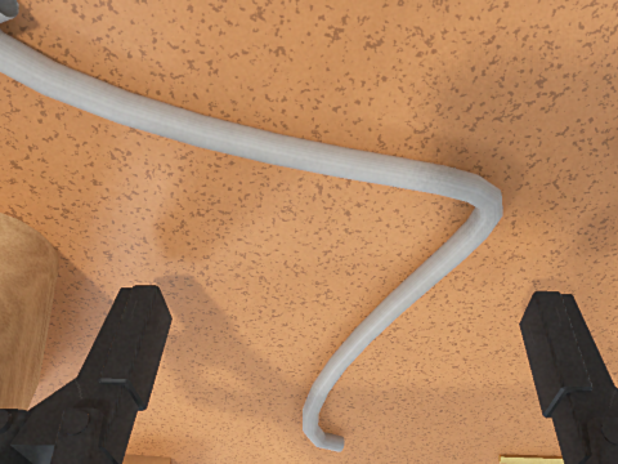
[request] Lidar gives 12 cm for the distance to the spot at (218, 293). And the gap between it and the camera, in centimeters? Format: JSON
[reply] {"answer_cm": 12}
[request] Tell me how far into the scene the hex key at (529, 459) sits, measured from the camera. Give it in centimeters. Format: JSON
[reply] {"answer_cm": 18.6}
